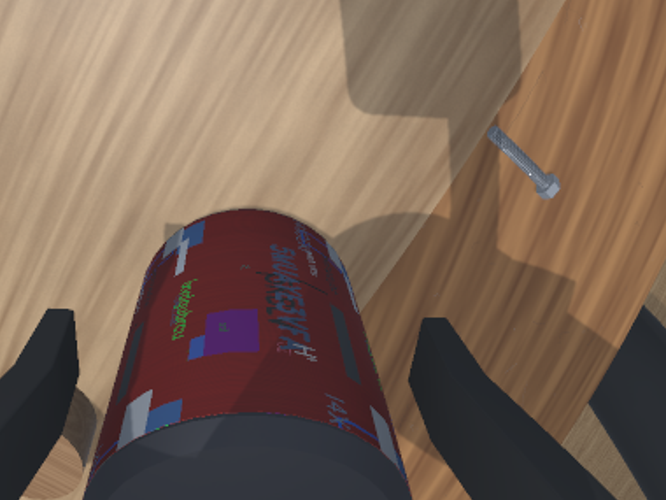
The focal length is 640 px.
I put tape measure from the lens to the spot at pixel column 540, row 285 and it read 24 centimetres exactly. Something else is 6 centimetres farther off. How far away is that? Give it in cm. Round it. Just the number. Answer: 30
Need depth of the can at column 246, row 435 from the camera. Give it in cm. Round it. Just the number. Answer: 11
